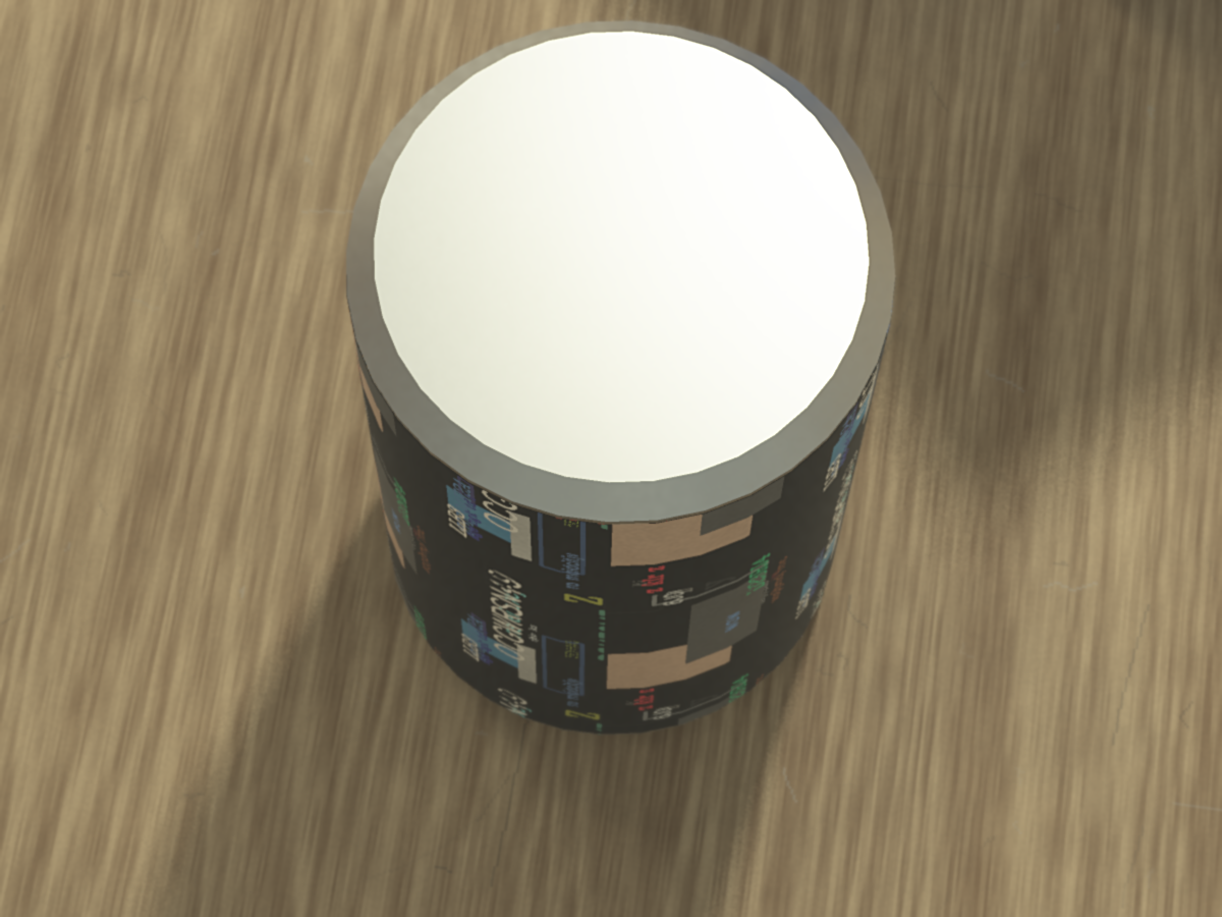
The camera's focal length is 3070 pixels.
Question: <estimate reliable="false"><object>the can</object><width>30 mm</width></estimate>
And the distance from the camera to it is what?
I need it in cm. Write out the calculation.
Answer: True size: about 7.3 cm
Edges: (368, 419), (888, 331)
Size in the image = sqrt((888 - 368)^2 + (419 - 331)^2) = 527 px
Distance = focal length * true size / size in the image = 3070 * 7.3 / 527 = 42.5 cm
